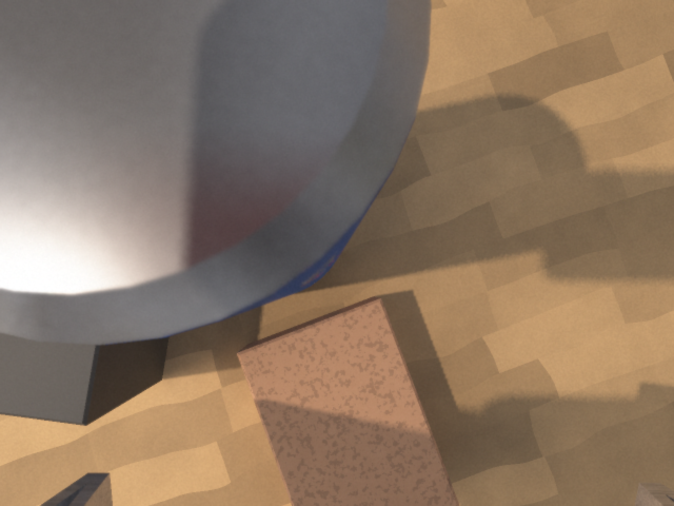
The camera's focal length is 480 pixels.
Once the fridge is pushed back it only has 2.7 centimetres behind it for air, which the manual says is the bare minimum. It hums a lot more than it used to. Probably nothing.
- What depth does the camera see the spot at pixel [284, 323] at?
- 16.6 centimetres.
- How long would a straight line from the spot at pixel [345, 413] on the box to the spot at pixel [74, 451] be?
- 9.4 centimetres.
